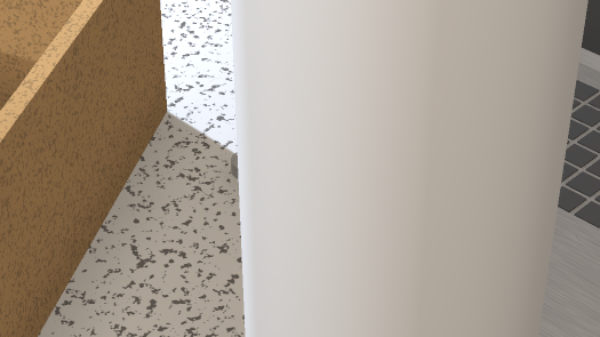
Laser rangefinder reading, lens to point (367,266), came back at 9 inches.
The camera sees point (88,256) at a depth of 22 inches.
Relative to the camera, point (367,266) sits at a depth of 9 inches.
